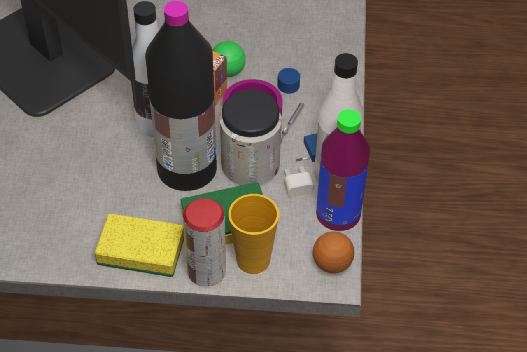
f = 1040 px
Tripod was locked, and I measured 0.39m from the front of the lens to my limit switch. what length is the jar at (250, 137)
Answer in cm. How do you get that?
Distance from the camera ≈ 147.4 cm
Edge pixels: (250, 90), (250, 183)
Span in pixels = 183 − 90 = 93 px
True span = distance from the camera × span in pixels / focal length = 147.4 × 93 / 1040 = 13.2 cm
